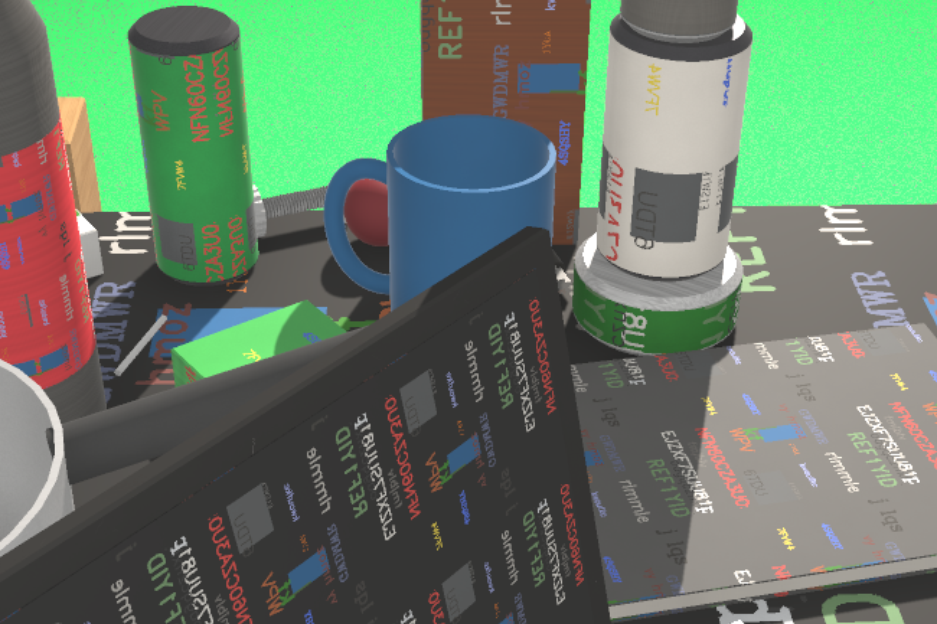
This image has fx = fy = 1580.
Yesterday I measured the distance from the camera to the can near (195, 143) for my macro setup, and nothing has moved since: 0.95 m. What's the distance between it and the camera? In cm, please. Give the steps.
Depth ≈ 95.0 cm (from the question)
So the depth is 95.0 cm.
